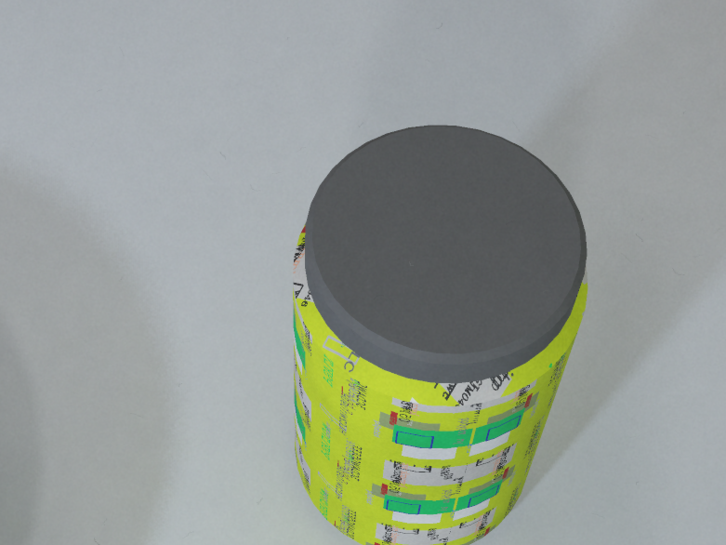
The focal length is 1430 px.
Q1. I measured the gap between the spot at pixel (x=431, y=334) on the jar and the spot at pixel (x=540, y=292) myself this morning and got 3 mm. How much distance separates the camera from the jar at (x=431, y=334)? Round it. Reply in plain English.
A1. Roughly 37 centimeters from the viewpoint.

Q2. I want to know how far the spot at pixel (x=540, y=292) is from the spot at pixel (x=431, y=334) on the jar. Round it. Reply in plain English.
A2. I think there's been a mix-up: it looks like 3 centimeters, not 3 mm.

